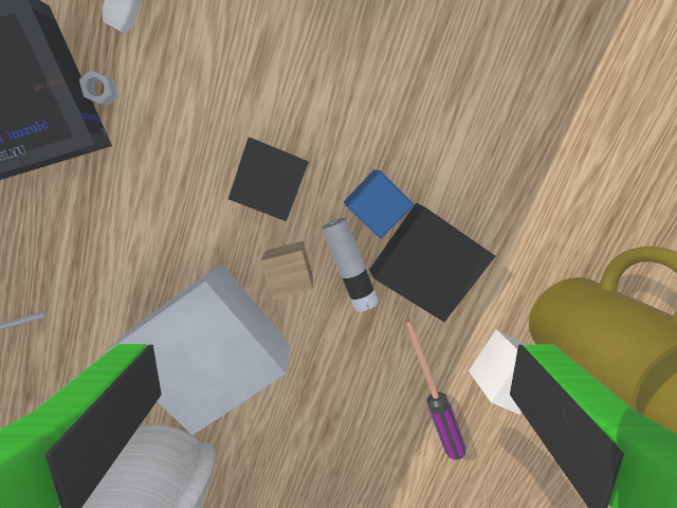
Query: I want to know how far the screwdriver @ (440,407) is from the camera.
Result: 27.2cm.
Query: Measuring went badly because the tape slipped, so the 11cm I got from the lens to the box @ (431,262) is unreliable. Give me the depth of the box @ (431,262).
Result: 23.6cm.
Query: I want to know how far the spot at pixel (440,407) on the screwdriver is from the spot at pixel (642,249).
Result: 17.4cm.
